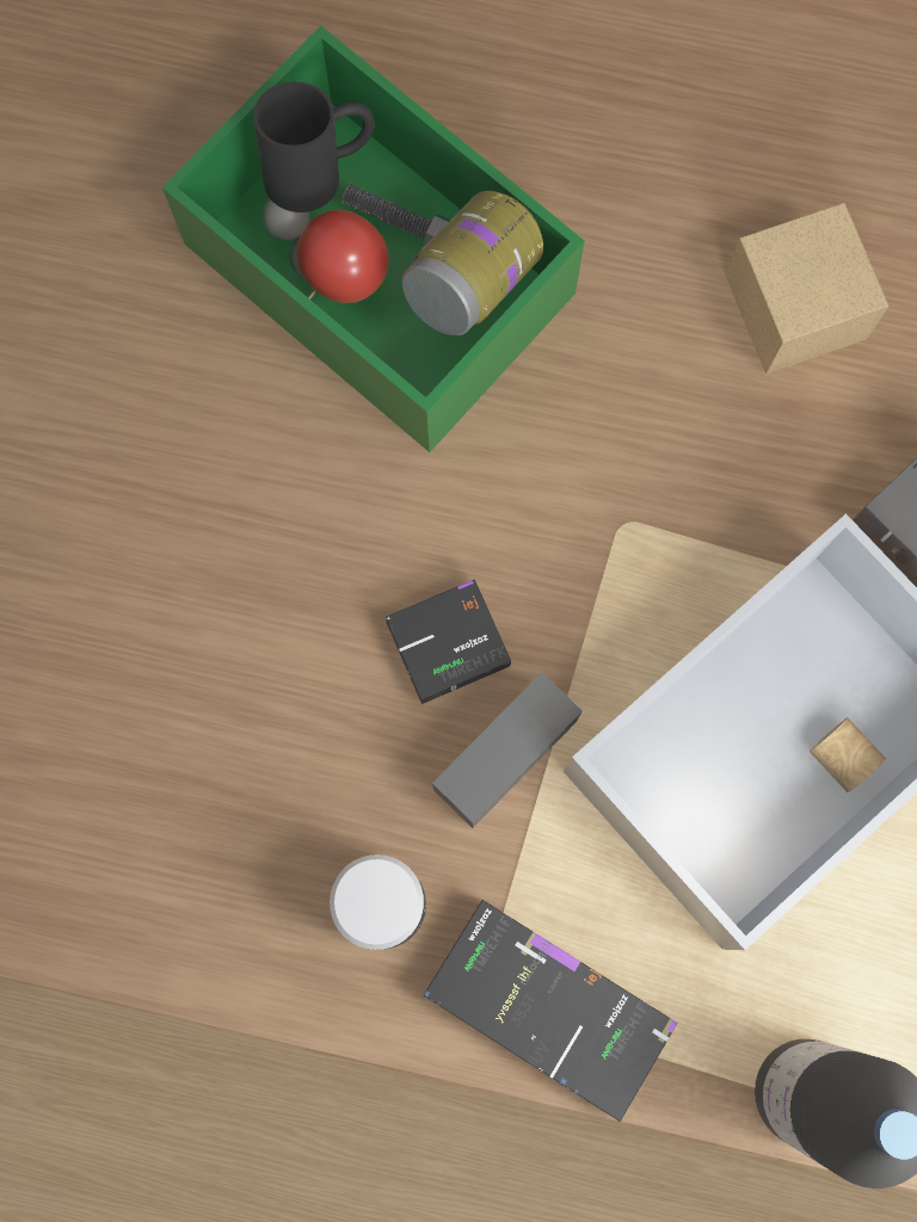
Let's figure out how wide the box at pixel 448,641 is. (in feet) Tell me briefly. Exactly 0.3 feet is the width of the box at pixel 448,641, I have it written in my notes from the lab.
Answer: Edge to edge, the box at pixel 448,641 spans 0.3 feet.
